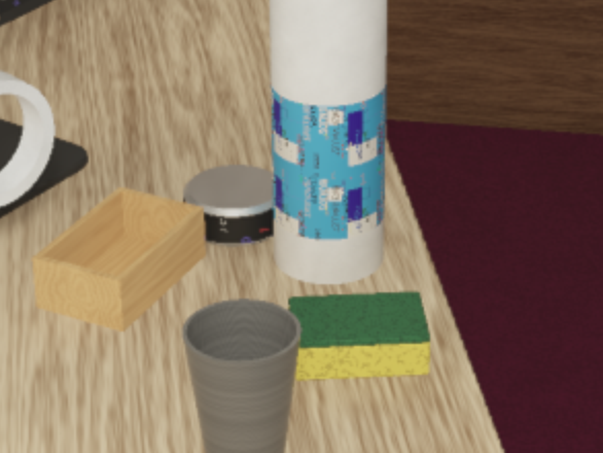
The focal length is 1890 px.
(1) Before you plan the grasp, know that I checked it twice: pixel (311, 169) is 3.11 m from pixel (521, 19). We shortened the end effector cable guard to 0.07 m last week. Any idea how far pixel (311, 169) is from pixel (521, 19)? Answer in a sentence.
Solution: It's 3.11 m, as stated.
